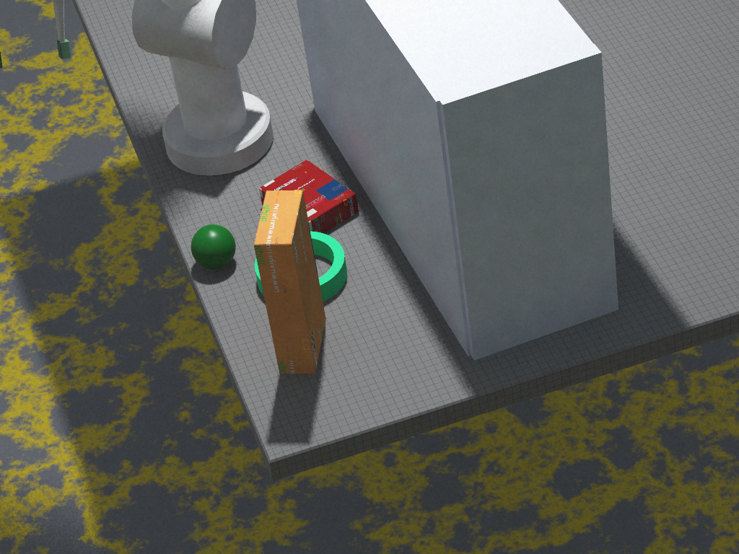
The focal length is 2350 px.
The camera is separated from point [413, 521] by 3.23 m.
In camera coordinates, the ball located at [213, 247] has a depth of 2.57 m.
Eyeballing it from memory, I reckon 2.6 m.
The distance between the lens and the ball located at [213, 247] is 2.57 m.
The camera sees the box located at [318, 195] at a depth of 2.63 m.
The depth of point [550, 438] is 3.31 m.
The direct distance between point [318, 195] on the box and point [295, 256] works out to 0.28 m.
